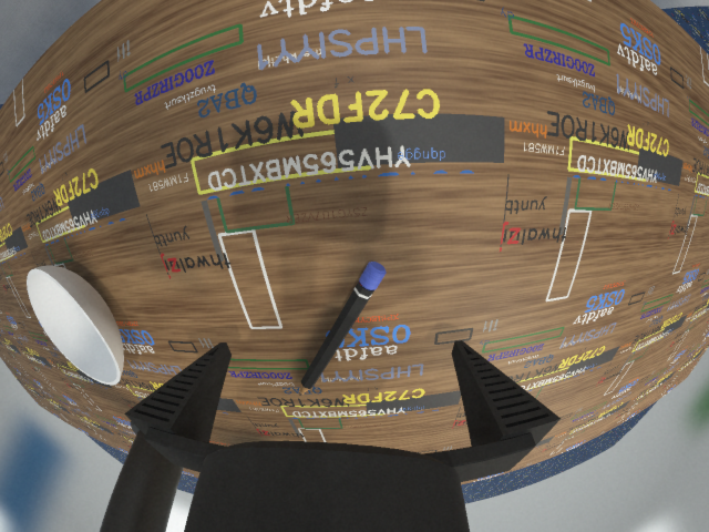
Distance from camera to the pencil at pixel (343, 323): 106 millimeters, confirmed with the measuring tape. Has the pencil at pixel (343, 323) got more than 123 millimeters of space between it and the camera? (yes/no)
No
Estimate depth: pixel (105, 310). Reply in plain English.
101 millimeters.
